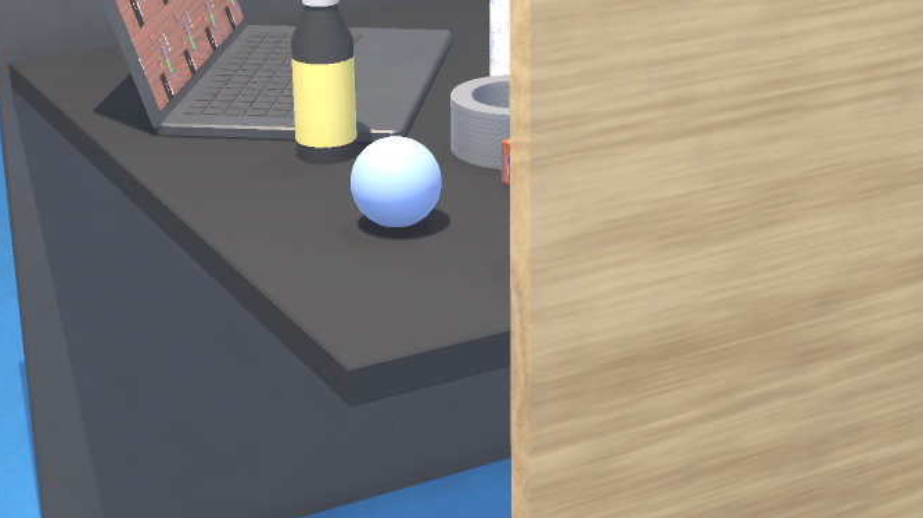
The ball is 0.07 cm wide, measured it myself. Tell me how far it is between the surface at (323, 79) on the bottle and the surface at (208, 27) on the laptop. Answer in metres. The distance is about 0.31 m.
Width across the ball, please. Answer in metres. Roughly 0.07 m. The 0.07 cm figure must have the wrong number or unit.
